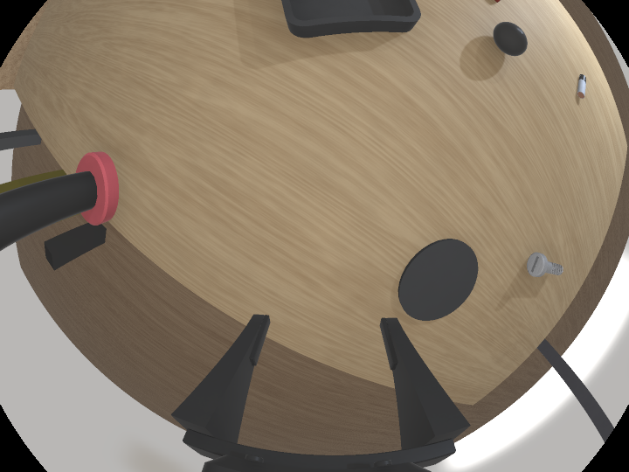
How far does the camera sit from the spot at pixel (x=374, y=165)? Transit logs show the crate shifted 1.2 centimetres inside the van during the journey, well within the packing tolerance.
Depth: 16.9 centimetres.
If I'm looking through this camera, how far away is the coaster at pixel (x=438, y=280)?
Its depth is about 19.6 centimetres.
